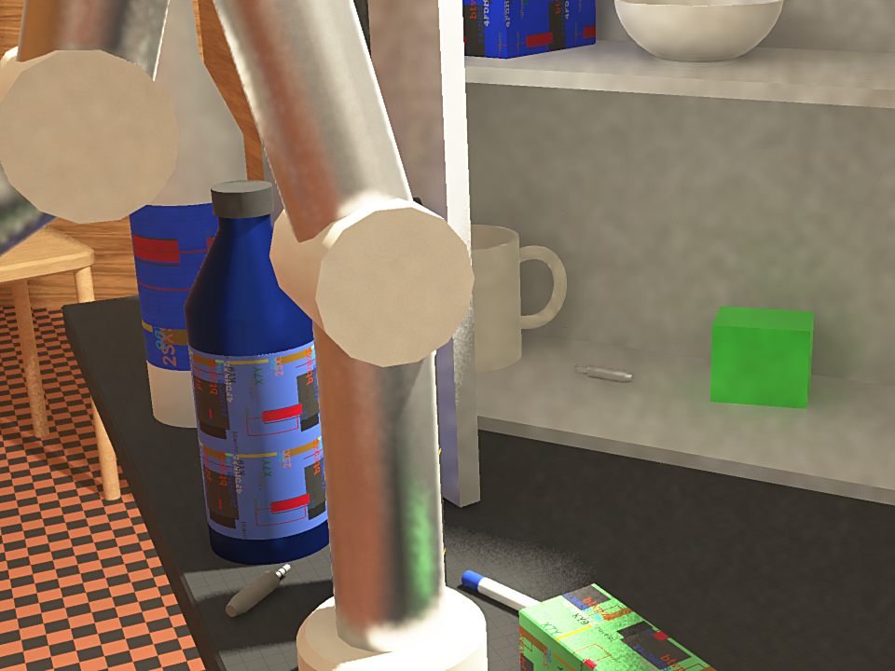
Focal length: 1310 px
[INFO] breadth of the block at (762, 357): 7 centimeters
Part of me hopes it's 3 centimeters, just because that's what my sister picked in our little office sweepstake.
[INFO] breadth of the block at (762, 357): 7 centimeters
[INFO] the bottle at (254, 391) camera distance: 66 centimeters
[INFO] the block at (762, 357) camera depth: 86 centimeters
